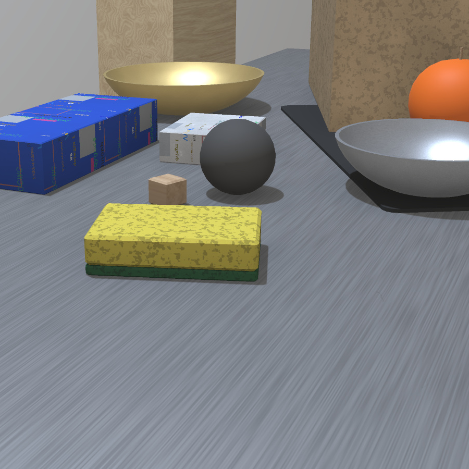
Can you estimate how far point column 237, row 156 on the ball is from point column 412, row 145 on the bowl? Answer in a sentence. The straight-line distance between point column 412, row 145 on the bowl and point column 237, row 156 on the ball is 17.7 cm.
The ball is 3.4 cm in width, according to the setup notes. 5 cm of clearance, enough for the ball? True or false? true
